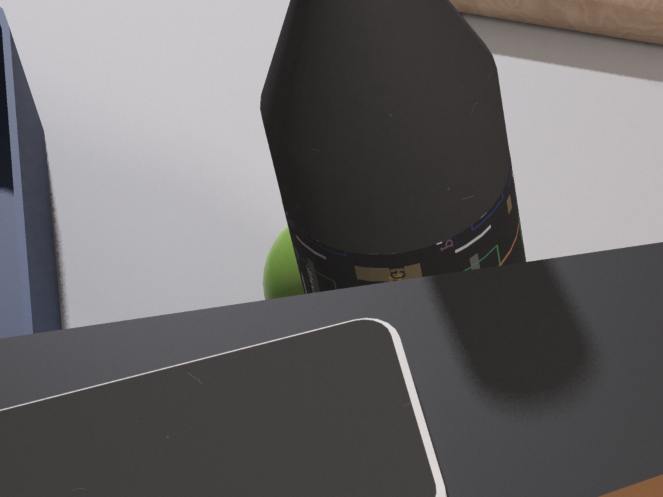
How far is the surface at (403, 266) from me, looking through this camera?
It's roughly 0.748 m from the lens.
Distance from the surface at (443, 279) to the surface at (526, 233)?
Somewhere around 0.325 m.
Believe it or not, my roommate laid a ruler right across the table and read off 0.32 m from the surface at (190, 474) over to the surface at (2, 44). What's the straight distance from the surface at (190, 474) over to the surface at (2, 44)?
It comes to 0.32 m.
